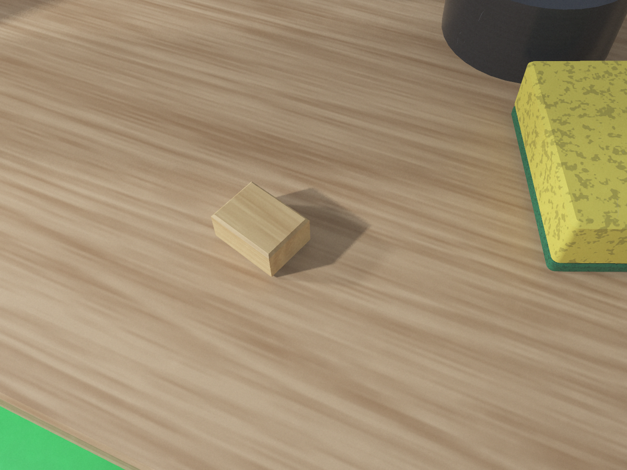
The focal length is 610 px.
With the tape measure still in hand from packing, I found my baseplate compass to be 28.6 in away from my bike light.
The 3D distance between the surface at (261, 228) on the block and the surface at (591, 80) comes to 6.8 in.
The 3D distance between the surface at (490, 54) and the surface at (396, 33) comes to 2.4 in.
